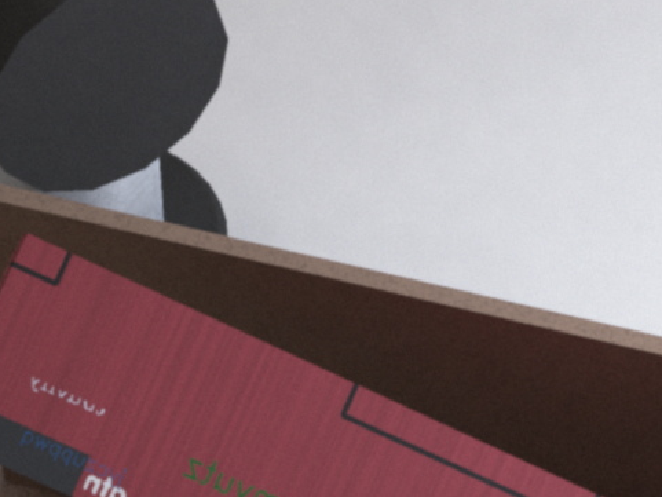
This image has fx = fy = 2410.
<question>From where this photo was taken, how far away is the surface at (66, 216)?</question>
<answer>0.835 m</answer>
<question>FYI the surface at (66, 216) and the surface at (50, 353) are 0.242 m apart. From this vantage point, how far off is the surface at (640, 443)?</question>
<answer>0.828 m</answer>
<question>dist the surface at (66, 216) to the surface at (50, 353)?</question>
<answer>0.242 m</answer>
